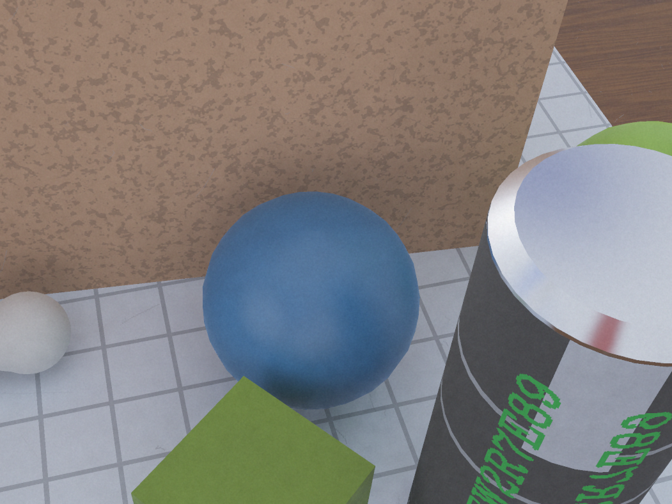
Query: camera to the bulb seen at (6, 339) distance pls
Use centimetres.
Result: 27 centimeters.
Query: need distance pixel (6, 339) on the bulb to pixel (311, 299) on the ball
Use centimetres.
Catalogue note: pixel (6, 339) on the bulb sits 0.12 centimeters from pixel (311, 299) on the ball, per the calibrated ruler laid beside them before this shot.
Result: Roughly 10.1 centimeters. The 0.12 centimeters figure must have the wrong number or unit.
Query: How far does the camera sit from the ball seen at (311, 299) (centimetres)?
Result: 24.1 centimeters.
